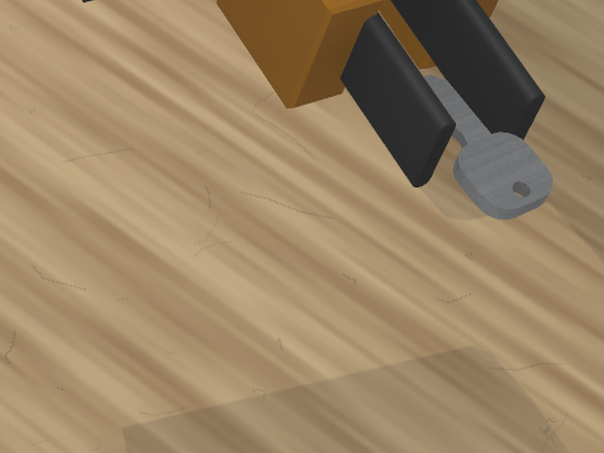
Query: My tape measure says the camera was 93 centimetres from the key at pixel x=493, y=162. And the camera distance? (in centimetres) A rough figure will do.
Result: 93
